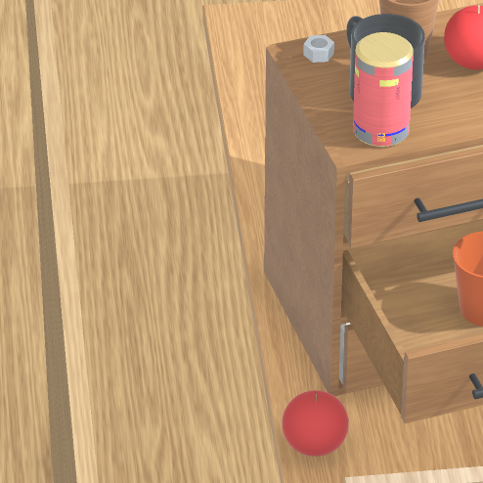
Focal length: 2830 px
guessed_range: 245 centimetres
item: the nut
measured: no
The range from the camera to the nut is 340 centimetres.
